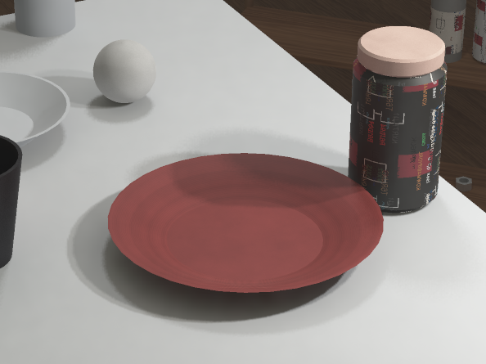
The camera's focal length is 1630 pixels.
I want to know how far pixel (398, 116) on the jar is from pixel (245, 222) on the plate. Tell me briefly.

0.14m or so.

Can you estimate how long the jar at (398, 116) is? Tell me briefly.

0.15m.

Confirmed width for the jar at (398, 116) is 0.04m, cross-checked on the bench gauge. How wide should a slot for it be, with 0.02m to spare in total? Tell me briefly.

That comes to 0.06m.

